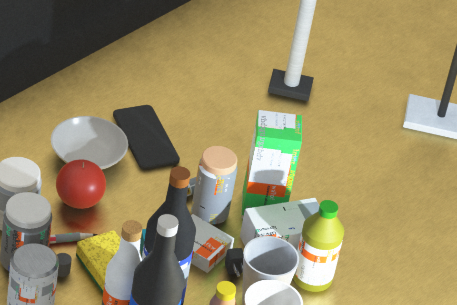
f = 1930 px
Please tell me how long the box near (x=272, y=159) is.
0.16 m

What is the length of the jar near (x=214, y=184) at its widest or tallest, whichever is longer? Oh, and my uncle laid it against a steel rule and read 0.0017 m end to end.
0.0017 m can't be right. It looks like about 0.13 m.

